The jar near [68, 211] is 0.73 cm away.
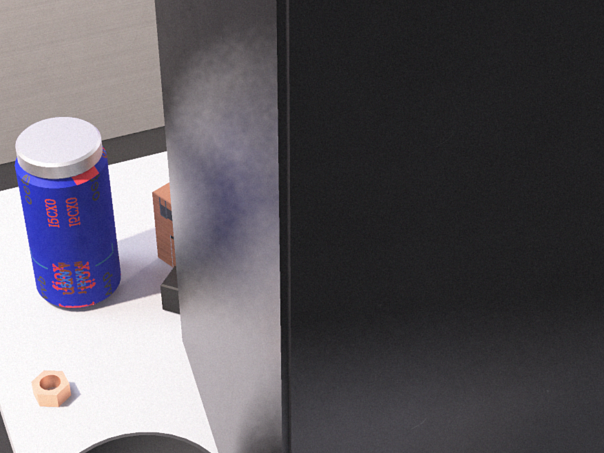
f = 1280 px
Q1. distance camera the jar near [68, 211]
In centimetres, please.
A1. It looks closer to 98.3 cm, so I'd double-check that 0.73 cm.

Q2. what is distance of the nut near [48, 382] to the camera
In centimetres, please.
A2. ~97.9 cm

